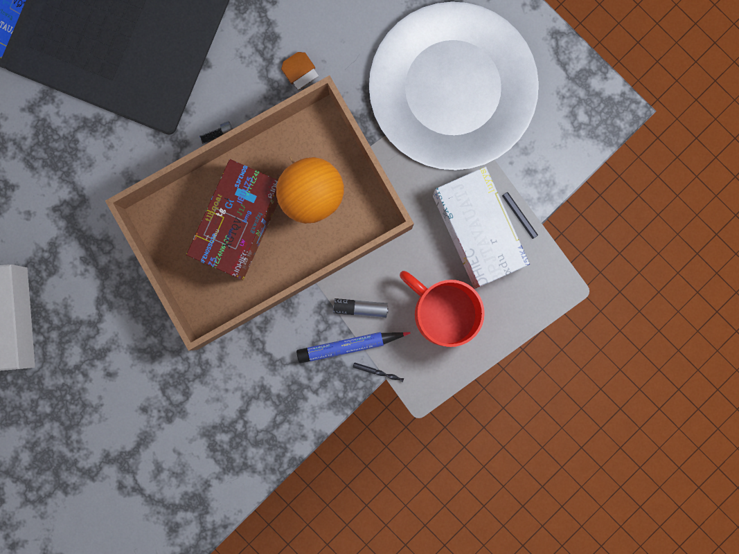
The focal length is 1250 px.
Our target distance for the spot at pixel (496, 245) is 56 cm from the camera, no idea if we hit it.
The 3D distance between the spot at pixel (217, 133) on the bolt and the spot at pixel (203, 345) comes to 26 cm.
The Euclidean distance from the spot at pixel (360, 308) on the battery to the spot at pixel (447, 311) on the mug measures 11 cm.
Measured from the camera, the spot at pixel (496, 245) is 146 cm away.
